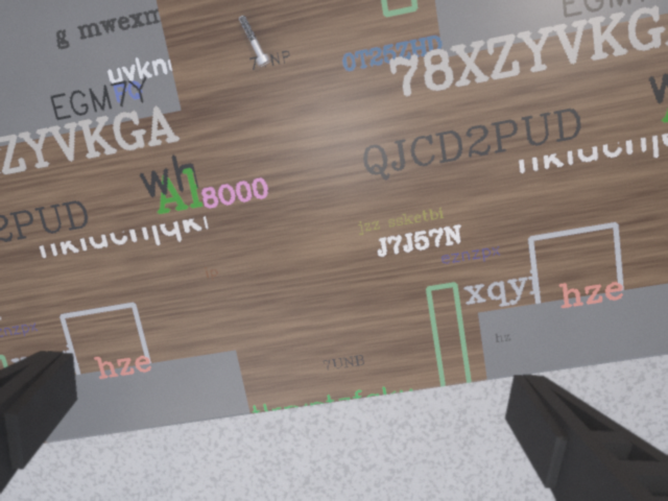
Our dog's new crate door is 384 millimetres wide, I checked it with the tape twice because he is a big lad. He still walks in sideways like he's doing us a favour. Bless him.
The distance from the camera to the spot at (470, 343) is 218 millimetres.
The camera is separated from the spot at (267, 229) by 214 millimetres.
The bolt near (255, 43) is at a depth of 196 millimetres.
